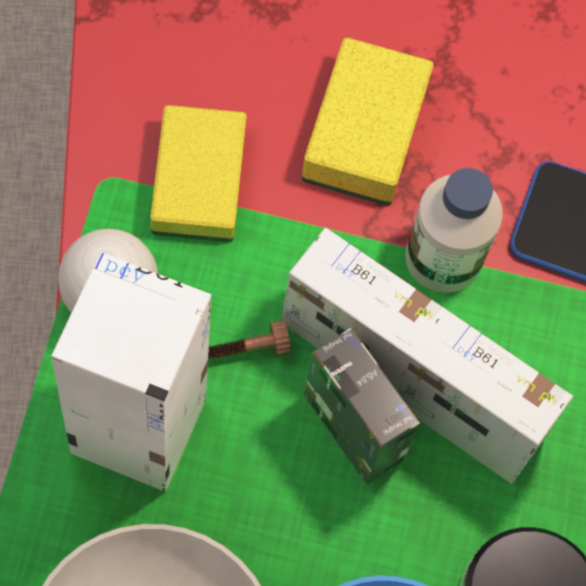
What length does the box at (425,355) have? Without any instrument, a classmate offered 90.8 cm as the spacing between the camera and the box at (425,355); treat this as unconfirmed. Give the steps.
Depth ≈ 108.0 cm
Endpoints: (294, 267), (542, 440)
Size in pixels = √((542 − 294)² + (440 − 267)²) = 302 px
Focal length ≈ 1740 px
Physical size = depth × size in pixels ÷ focal length = 108.0 × 302 ÷ 1740 = 18.7 cm
